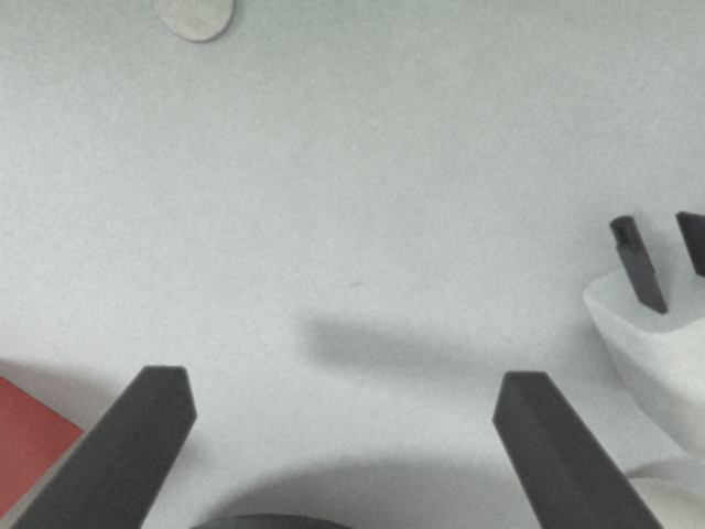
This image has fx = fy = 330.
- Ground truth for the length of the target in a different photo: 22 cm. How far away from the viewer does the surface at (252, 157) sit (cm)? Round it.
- Roughly 8 cm
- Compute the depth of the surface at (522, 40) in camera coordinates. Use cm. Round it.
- Roughly 7 cm
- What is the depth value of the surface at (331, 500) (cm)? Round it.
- Roughly 12 cm
